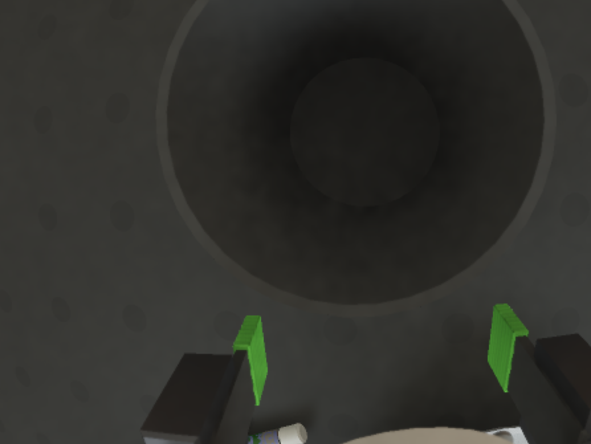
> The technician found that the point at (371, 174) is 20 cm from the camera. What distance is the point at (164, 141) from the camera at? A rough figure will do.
~12 cm.
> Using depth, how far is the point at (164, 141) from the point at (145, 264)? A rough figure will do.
~14 cm.
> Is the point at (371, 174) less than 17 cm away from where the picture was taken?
No.
